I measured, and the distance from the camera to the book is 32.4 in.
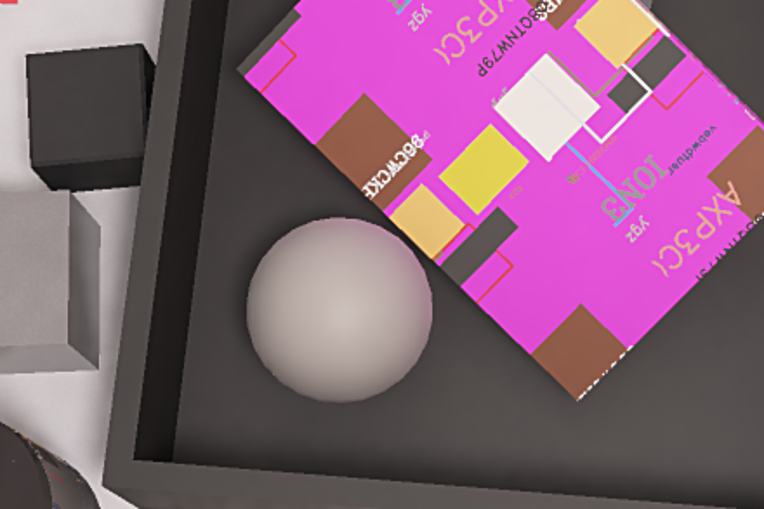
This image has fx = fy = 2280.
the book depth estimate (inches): 32.4
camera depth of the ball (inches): 31.1
